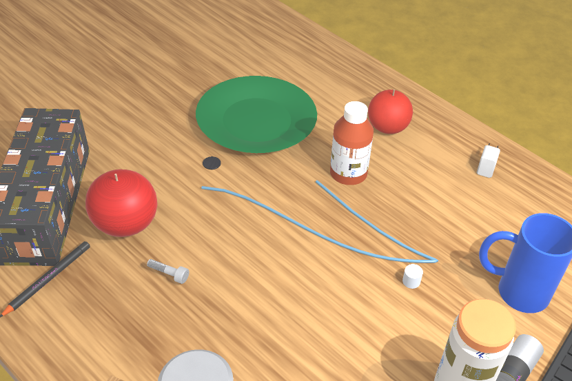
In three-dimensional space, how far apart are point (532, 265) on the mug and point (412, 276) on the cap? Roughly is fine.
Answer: 14 cm
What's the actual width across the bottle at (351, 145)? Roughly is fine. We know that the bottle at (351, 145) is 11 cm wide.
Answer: 11 cm
